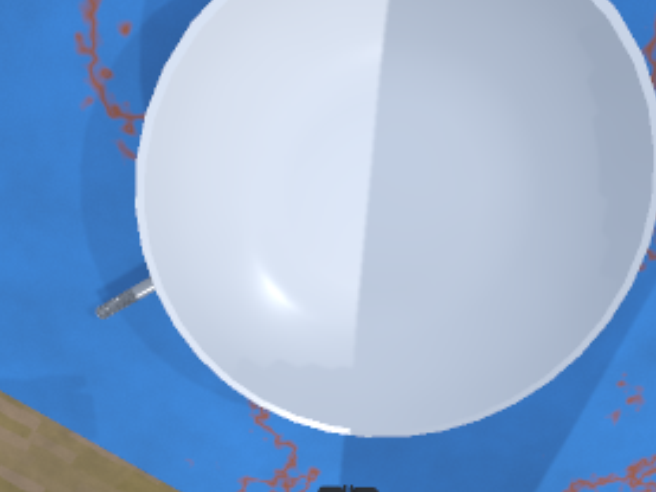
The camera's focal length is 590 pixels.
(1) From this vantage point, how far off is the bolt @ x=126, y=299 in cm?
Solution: Its depth is about 24.3 cm.
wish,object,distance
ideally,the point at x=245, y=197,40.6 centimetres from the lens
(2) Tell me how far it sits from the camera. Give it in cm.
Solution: Roughly 23.3 cm from the viewpoint.
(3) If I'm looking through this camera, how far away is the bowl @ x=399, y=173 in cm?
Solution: It's roughly 23.4 cm from the lens.
